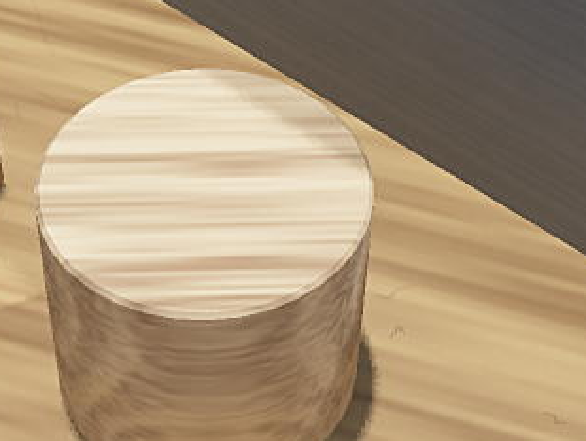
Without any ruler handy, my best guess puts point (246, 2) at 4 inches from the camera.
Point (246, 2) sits 12 inches from the camera.
